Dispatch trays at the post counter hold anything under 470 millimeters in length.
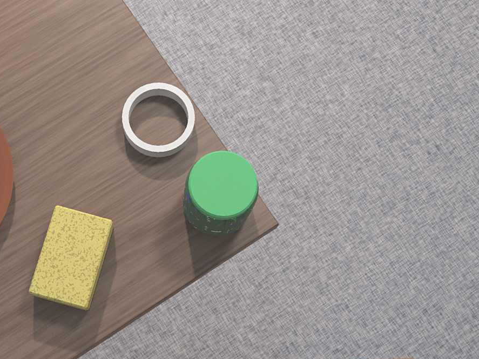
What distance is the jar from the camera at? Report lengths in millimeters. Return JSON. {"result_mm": 877}
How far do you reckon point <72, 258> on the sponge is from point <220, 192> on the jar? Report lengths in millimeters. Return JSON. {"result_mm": 196}
